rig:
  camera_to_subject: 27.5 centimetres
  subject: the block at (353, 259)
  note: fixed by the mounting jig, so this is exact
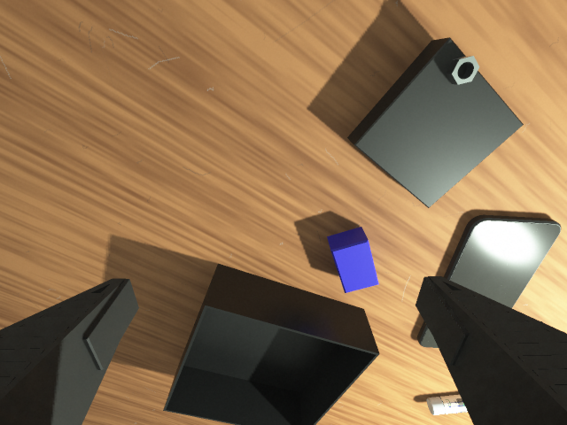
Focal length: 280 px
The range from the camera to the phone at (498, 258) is 29.9 centimetres.
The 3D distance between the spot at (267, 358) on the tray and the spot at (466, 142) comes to 34.9 centimetres.
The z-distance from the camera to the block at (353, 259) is 27.5 centimetres.
